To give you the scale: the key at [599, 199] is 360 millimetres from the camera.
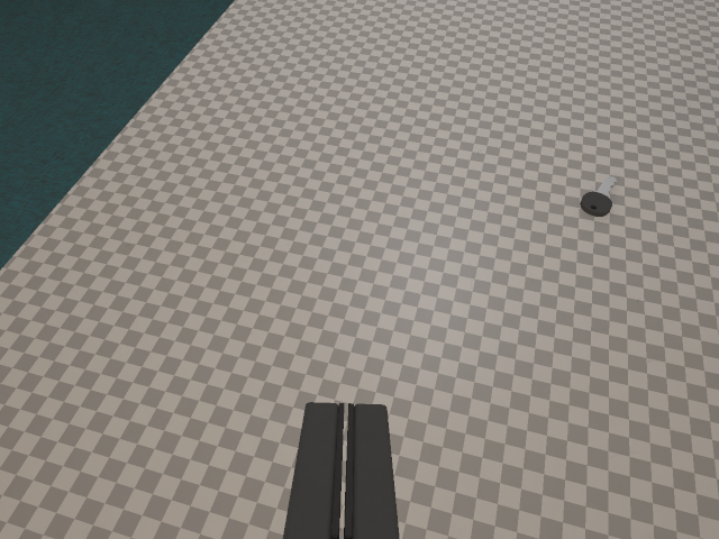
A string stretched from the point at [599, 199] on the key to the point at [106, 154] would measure 347 millimetres.
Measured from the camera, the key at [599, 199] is 360 millimetres away.
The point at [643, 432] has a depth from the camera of 267 millimetres.
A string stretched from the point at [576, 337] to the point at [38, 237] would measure 333 millimetres.
